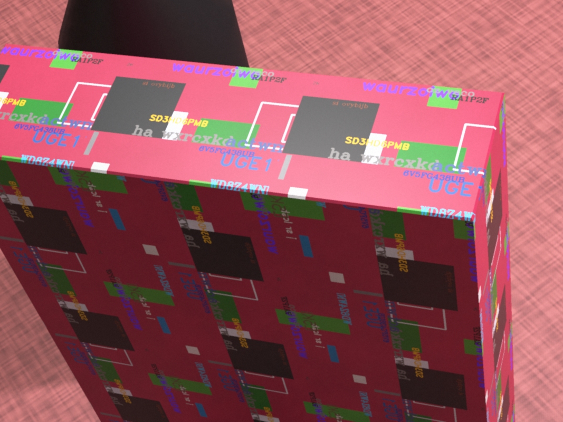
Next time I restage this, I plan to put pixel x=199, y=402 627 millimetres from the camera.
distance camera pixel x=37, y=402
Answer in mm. 758
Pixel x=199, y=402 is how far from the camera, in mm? 578
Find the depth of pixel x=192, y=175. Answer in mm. 436
